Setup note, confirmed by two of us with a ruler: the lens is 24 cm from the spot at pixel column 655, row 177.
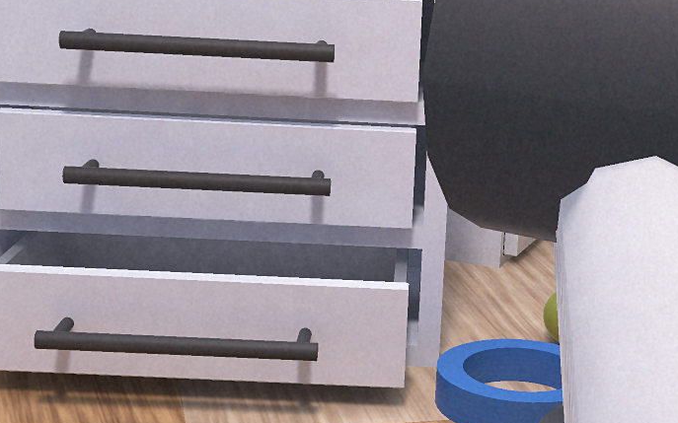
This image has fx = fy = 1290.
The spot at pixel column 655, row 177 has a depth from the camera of 24 cm.
